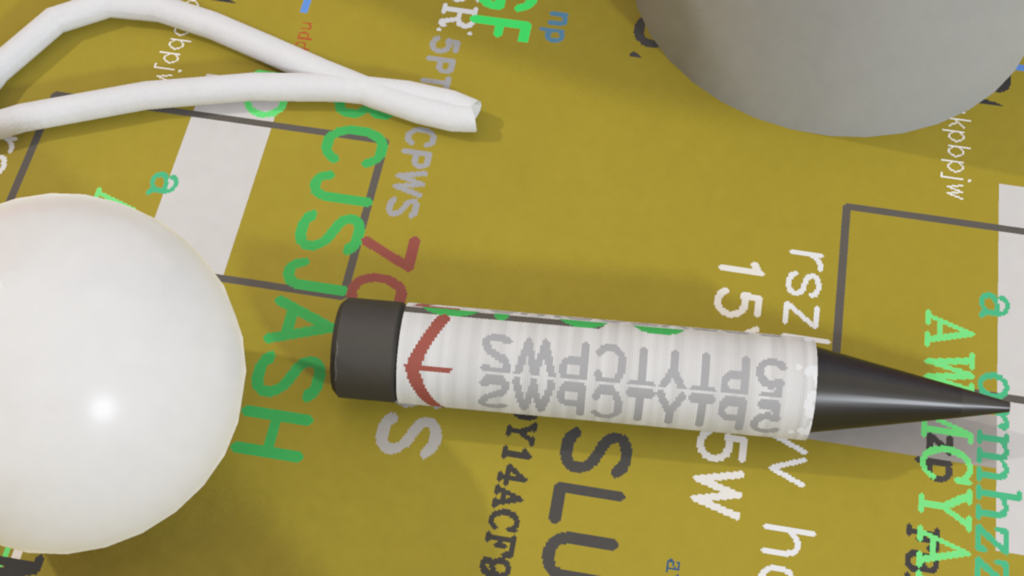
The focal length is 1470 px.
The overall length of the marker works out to 12 cm.
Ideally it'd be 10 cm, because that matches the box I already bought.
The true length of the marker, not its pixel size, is 12 cm.
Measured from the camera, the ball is 21 cm away.
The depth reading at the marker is 25 cm.
